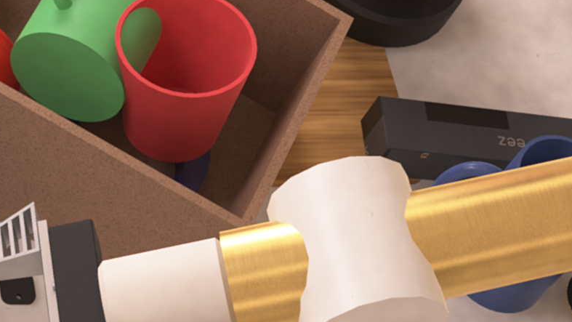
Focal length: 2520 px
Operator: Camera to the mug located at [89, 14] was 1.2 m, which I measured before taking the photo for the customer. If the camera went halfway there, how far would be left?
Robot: 0.6 m.
